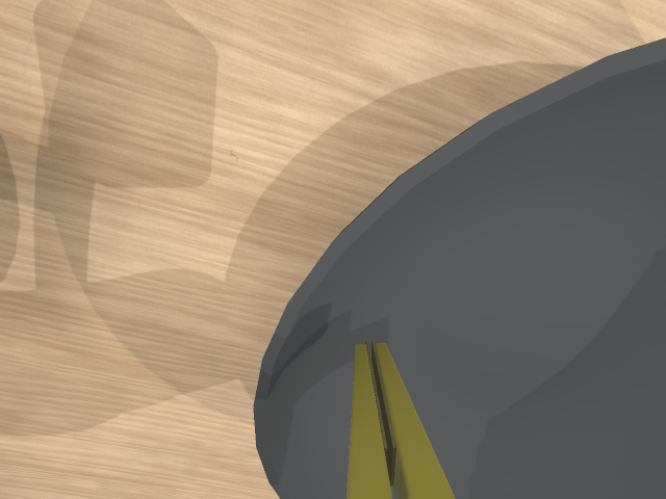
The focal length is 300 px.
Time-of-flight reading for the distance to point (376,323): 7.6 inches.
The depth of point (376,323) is 7.6 inches.
